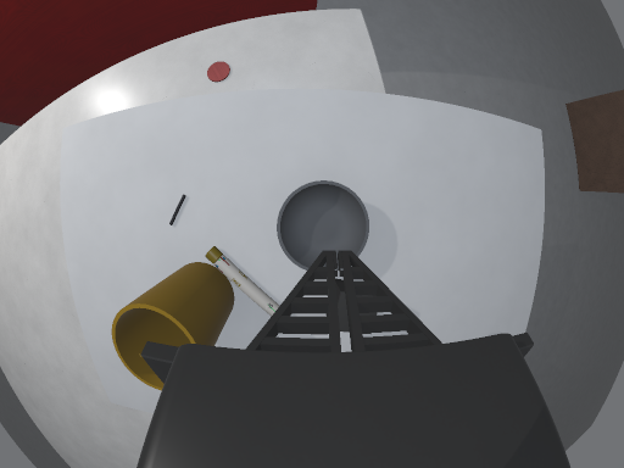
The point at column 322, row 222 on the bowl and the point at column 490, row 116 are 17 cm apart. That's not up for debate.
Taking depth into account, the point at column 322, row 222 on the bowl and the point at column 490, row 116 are 17 cm apart.
